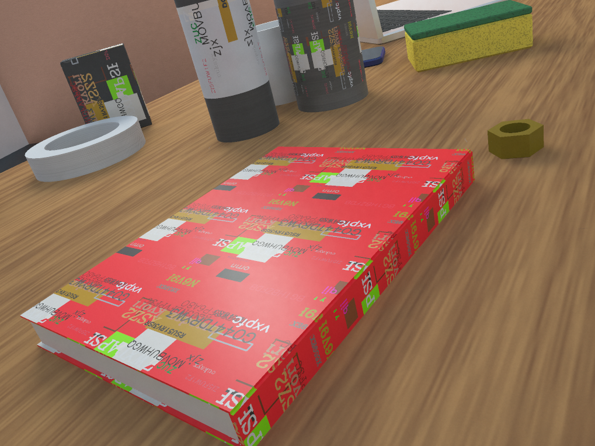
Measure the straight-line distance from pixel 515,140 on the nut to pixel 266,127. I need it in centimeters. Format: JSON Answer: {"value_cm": 22.6}
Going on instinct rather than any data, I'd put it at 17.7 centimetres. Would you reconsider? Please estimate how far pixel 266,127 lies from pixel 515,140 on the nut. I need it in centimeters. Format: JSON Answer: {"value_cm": 22.6}
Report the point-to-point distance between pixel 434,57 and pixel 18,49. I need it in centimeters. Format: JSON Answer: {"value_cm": 401.3}
